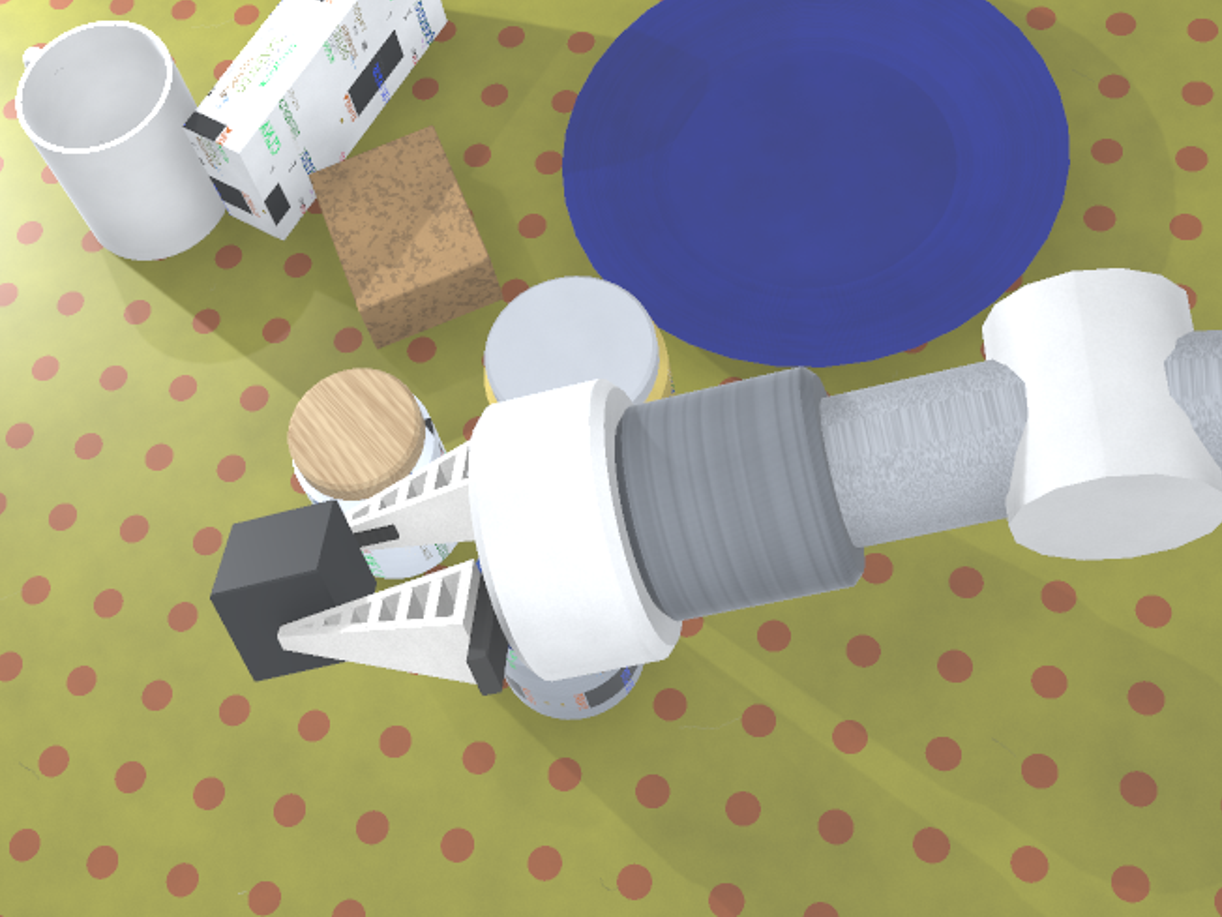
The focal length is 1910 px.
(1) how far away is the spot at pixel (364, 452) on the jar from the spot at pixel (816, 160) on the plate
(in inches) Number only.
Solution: 12.6
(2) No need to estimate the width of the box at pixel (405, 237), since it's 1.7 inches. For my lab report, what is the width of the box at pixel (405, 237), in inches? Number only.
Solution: 1.7
